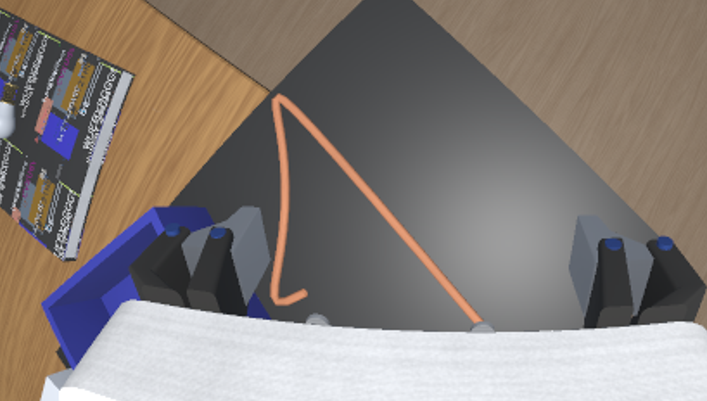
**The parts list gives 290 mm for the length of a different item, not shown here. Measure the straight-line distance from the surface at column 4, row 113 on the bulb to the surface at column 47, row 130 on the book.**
49 mm

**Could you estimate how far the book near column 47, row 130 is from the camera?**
371 mm

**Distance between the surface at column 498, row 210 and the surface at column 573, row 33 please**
836 mm

